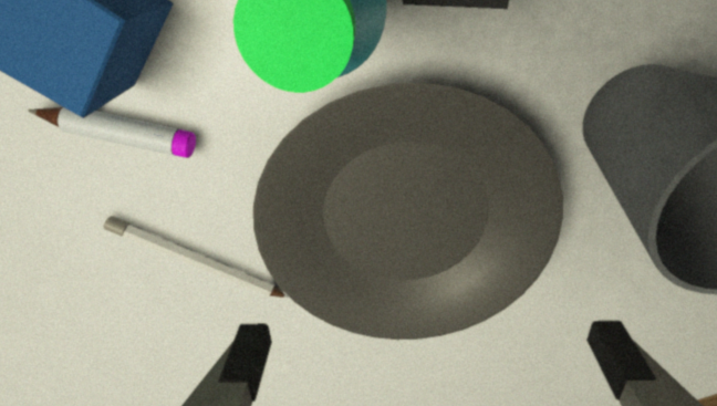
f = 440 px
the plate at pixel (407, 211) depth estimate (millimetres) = 299
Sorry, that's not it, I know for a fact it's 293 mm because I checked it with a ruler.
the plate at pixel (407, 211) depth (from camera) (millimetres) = 293
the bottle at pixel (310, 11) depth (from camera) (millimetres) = 108
